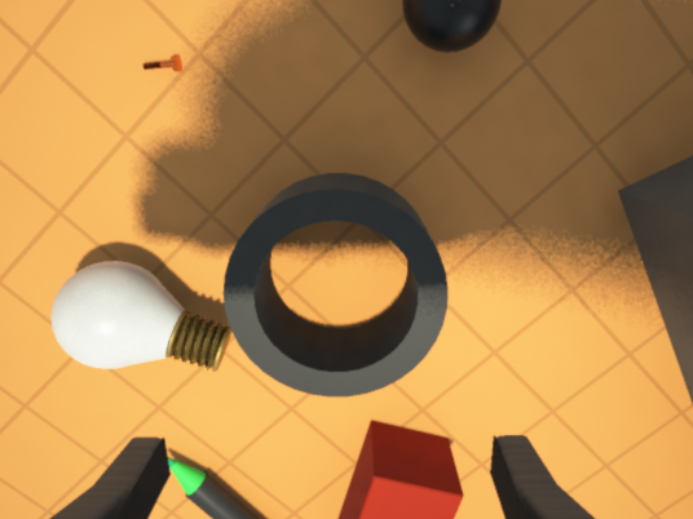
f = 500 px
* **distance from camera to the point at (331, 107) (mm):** 254
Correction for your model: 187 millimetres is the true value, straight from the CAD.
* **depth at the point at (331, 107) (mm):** 187
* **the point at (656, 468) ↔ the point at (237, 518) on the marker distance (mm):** 198
